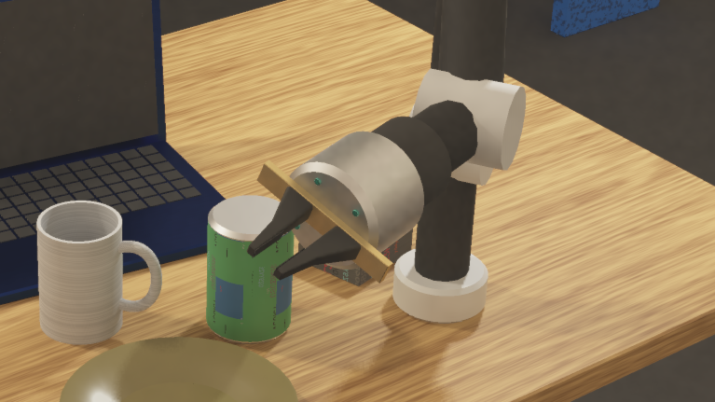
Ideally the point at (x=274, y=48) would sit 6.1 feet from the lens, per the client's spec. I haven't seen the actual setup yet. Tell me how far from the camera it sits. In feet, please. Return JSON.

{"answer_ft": 7.3}

